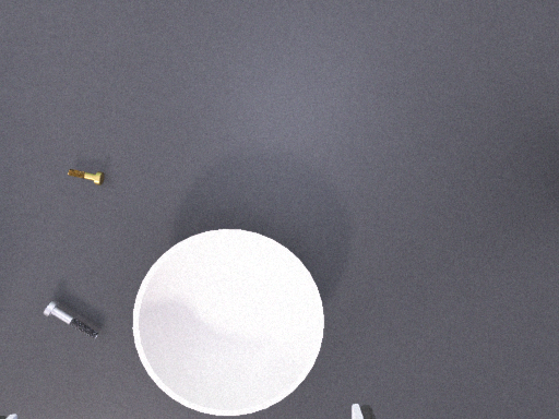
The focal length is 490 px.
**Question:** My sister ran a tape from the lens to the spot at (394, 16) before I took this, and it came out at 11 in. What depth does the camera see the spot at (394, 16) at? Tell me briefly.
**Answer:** It's 11 in away.

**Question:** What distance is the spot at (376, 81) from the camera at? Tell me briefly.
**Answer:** The depth is 11 in.

